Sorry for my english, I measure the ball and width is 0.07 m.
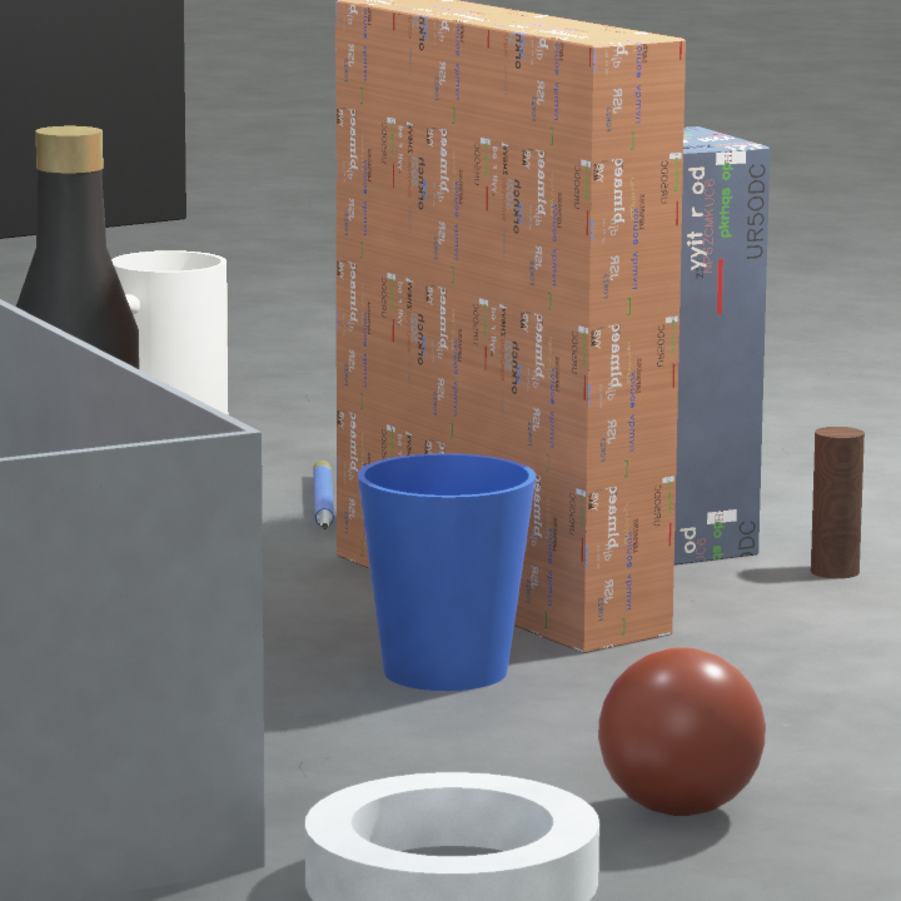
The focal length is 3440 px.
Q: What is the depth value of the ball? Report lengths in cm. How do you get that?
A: True span ≈ 7.0 cm (your figure)
Endpoints: (623, 672), (741, 790)
Span in the image = √((741 − 623)² + (790 − 672)²) = 167 px
Distance from the camera = focal length × true span / span in the image = 3440 × 7.0 / 167 = 144.2 cm
